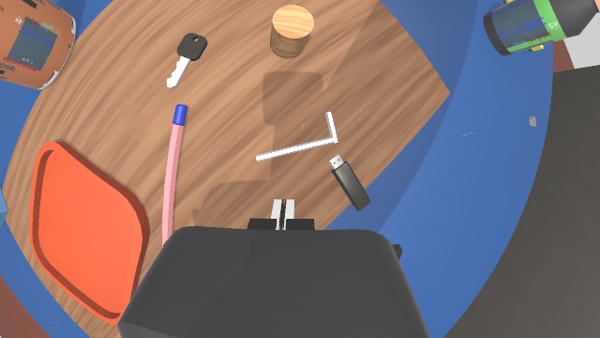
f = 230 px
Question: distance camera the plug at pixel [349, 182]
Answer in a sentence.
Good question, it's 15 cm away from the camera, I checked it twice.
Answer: Along the camera's viewing axis, the plug at pixel [349, 182] is 15 cm out.

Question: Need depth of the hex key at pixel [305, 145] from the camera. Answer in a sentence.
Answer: The z-distance from the camera to the hex key at pixel [305, 145] is 14.5 cm.

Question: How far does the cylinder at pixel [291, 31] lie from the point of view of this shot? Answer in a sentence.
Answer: The depth of the cylinder at pixel [291, 31] is 11.1 cm.

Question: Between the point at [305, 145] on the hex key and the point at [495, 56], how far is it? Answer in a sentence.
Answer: Going straight from the point at [305, 145] on the hex key to the point at [495, 56] covers 26.6 cm.

